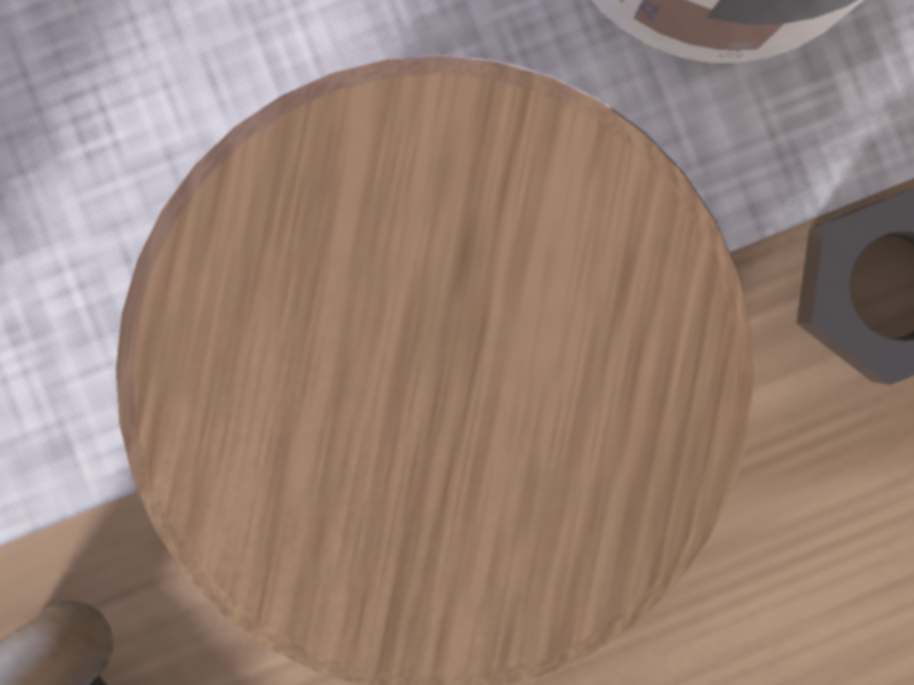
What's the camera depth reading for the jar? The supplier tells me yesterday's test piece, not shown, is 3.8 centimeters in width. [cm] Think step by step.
True size ≈ 5.9 cm
Edge pixels: (126, 452), (744, 298)
Size in pixels = √((744 - 126)² + (452 - 298)²) = 637 px
Focal length ≈ 1890 px
Distance = focal length × true size / size in pixels = 1890 × 5.9 / 637 = 17.5 cm
